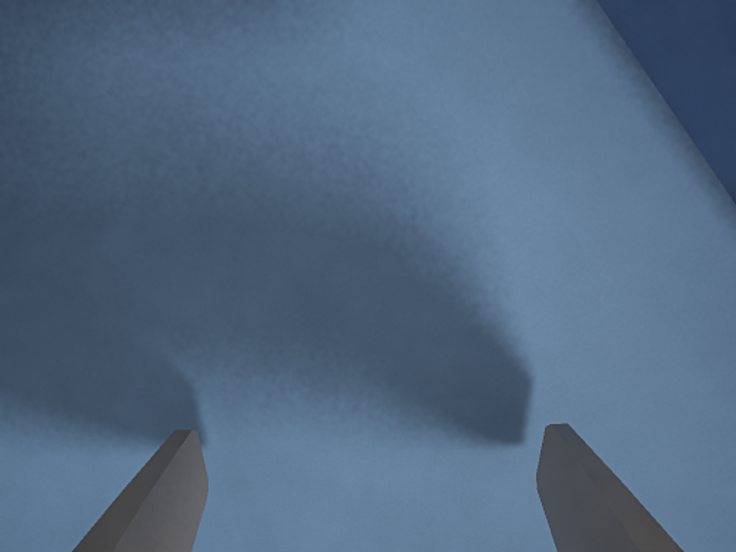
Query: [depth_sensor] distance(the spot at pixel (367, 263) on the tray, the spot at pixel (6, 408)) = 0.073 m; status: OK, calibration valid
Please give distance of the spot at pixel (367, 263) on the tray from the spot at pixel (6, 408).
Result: 0.073 m
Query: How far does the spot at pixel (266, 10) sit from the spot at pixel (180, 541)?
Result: 0.076 m
